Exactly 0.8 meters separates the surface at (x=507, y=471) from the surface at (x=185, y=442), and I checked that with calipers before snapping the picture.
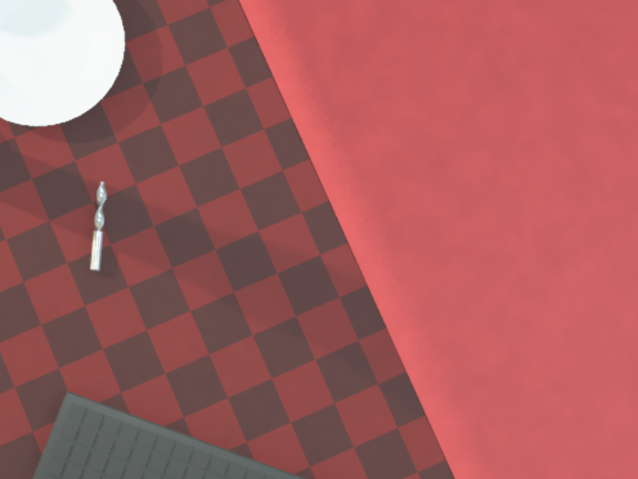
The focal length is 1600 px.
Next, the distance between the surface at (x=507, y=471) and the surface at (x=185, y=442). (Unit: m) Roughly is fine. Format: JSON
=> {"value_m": 0.8}
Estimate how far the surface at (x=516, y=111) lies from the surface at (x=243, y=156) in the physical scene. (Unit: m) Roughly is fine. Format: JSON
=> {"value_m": 0.8}
